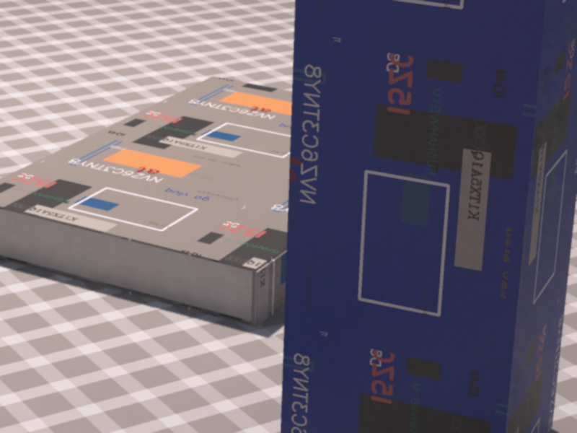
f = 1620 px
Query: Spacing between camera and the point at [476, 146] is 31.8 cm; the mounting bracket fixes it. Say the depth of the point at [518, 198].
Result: ~31.8 cm.
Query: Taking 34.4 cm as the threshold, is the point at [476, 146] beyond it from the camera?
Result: No.
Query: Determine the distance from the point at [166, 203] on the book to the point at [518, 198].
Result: ~17 cm.
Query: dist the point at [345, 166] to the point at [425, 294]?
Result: ~3.1 cm.
